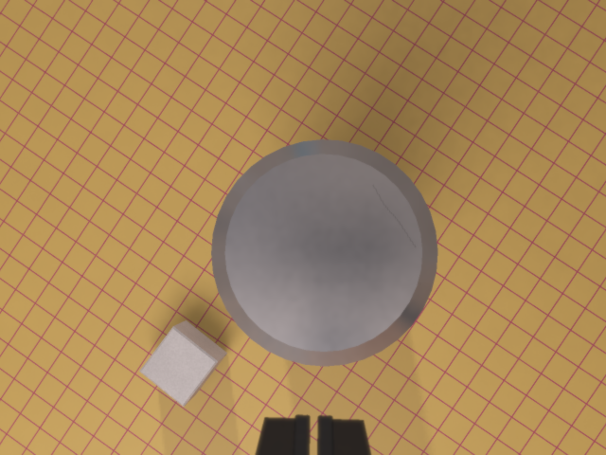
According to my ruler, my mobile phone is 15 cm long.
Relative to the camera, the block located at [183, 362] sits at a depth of 26.3 cm.
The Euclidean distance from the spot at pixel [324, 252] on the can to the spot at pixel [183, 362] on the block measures 13.4 cm.
